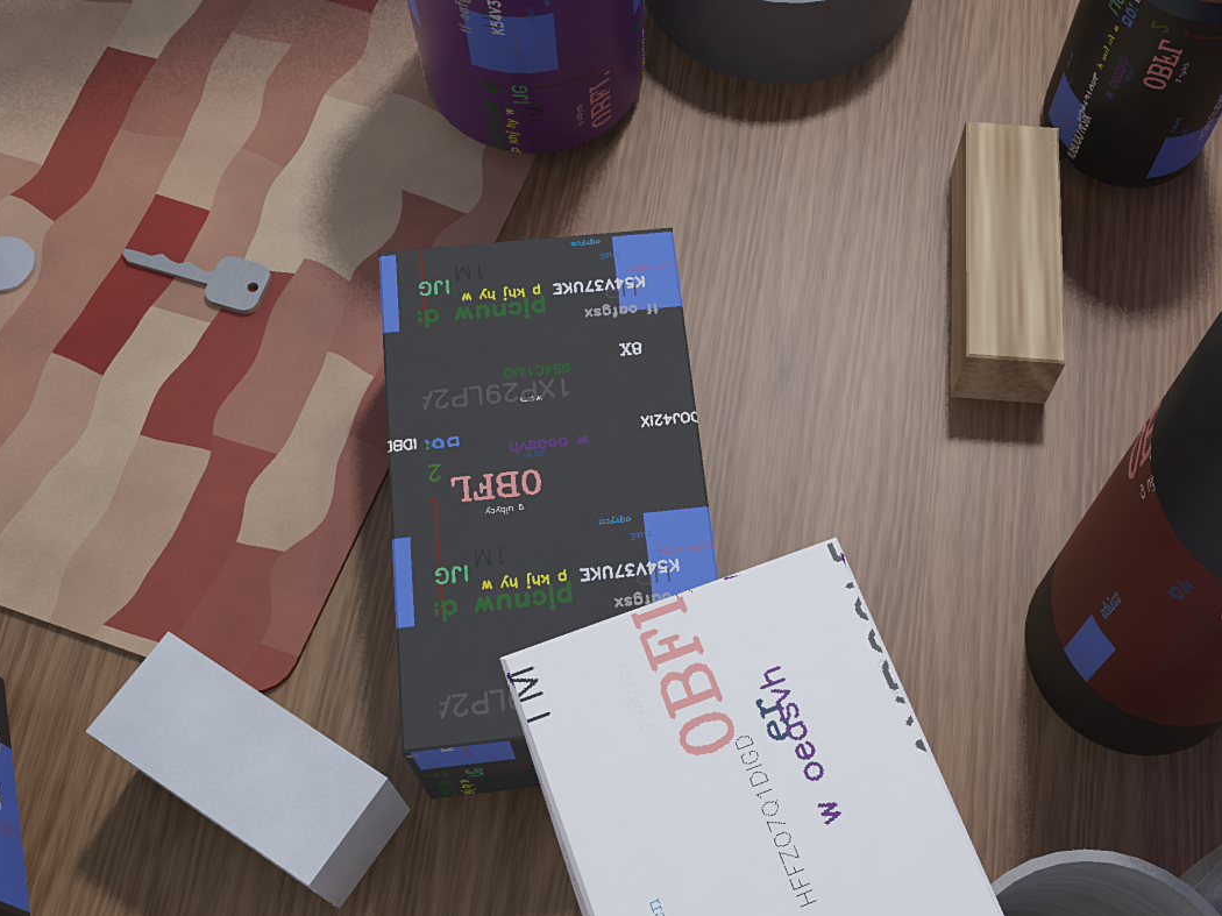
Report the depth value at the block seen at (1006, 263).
55.7 centimetres
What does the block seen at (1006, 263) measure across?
3.9 centimetres
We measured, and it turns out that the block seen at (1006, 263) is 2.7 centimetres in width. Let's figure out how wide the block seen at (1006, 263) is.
2.7 centimetres
